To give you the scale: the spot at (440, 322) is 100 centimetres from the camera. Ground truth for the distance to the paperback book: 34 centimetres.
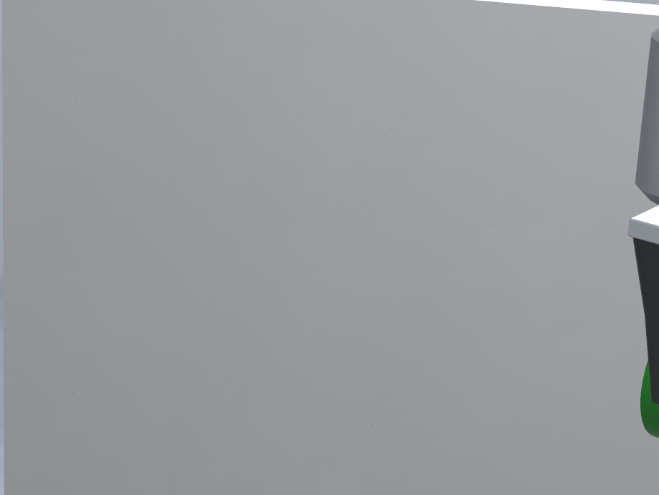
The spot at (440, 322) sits 100 centimetres from the camera.
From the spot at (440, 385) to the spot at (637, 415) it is 10 centimetres.
